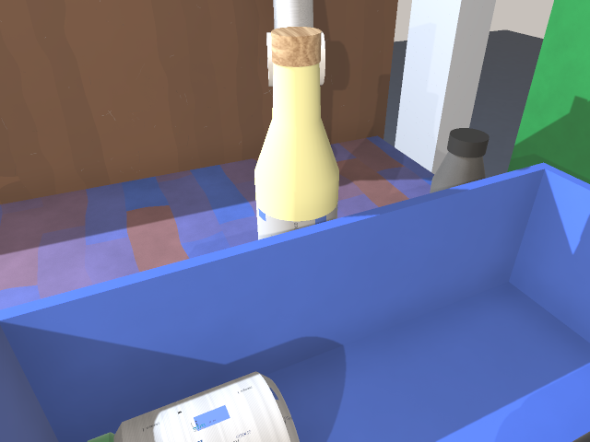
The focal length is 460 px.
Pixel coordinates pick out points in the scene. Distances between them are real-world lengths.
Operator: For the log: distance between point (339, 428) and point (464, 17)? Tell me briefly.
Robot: About 49.6 inches apart.
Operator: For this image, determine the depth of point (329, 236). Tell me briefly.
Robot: Estimated at 11.8 inches.
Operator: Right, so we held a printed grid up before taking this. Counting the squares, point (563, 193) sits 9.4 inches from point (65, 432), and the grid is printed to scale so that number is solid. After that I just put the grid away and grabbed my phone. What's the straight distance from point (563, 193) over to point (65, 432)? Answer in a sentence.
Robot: It comes to 9.4 inches.
